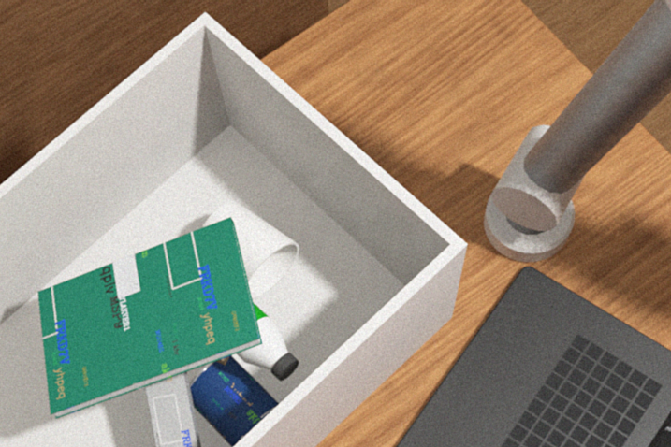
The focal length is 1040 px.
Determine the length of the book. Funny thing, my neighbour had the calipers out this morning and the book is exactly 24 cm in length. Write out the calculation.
Real size = 24.0 cm, as given
Answer: 24.0 cm
